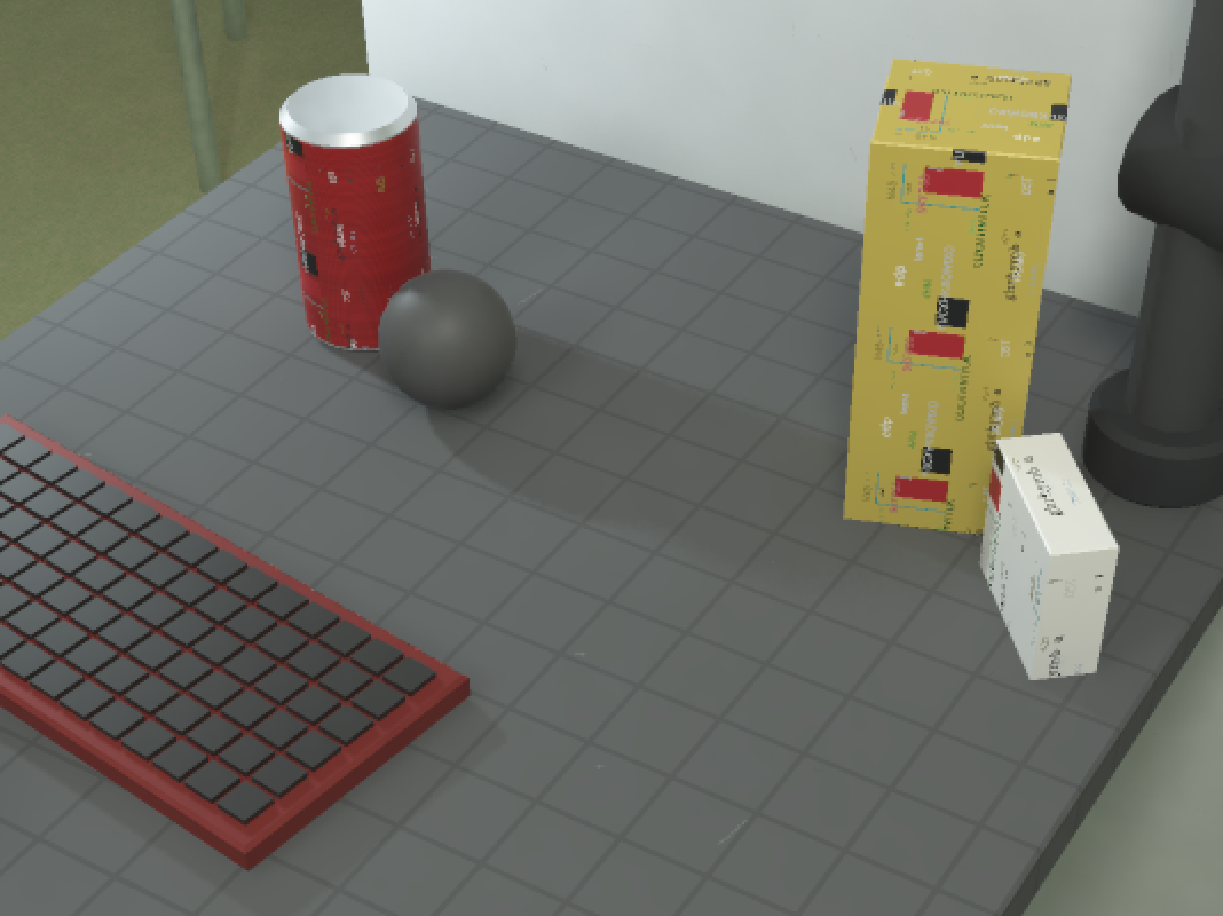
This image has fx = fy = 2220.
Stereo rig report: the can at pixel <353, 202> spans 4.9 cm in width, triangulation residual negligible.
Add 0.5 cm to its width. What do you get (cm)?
5.4 cm
